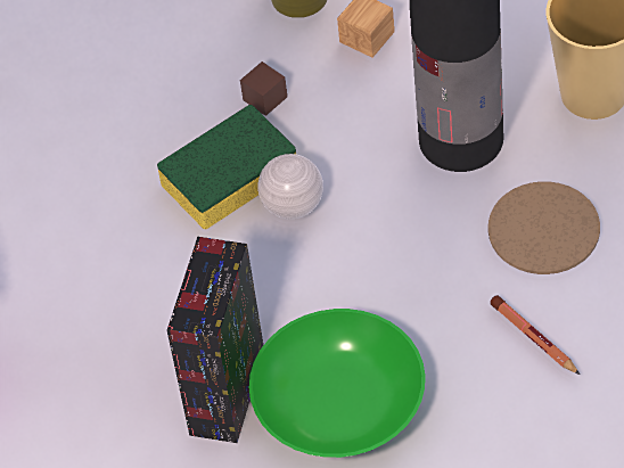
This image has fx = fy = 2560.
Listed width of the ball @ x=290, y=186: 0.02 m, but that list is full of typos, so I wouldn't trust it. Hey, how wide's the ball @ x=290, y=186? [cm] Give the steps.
Distance from the camera ≈ 221.1 cm
Edge pixels: (267, 209), (312, 164)
Apparent size = √((312 - 267)² + (209 - 164)²) = 64 px
Real size = distance from the camera × apparent size / focal length = 221.1 × 64 / 2560 = 5.5 cm
